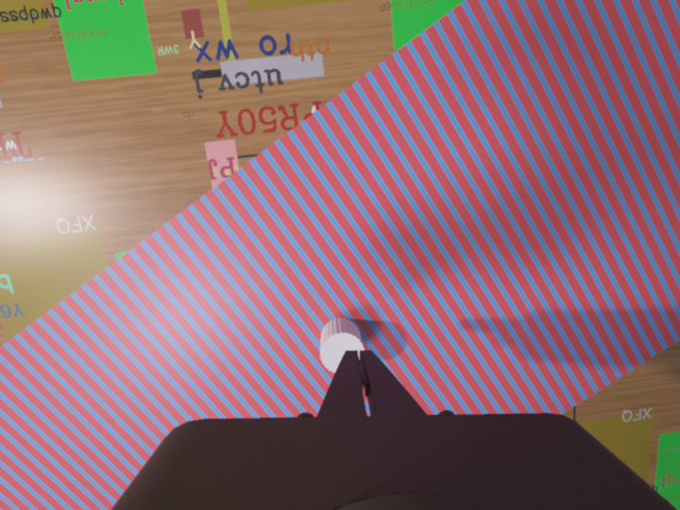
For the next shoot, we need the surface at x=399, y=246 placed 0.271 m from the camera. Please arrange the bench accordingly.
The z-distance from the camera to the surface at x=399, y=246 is 0.16 m.
